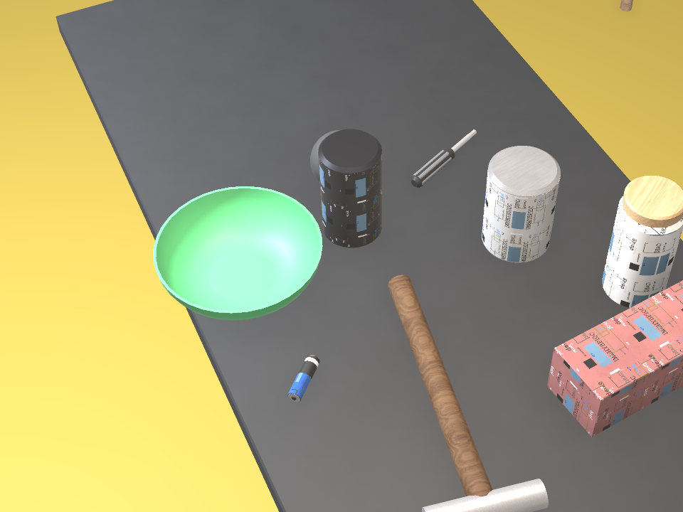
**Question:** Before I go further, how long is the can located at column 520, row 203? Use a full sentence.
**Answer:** The longest visible dimension of the can located at column 520, row 203 is 0.126 m.

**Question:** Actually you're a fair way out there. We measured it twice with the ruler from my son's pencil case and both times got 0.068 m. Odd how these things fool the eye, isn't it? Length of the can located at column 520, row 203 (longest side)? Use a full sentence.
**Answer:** The overall length of the can located at column 520, row 203 works out to 0.068 m.

